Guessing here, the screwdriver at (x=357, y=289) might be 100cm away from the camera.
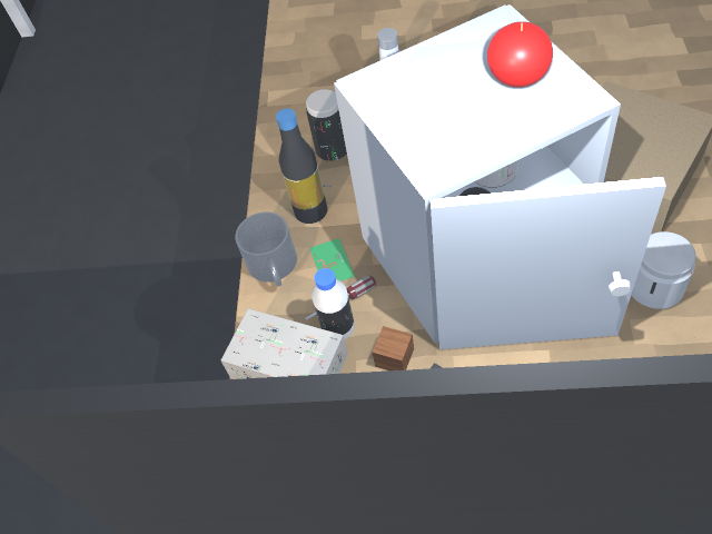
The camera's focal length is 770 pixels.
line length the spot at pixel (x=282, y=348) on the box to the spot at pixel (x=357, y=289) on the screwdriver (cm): 17
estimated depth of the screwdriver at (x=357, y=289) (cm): 123
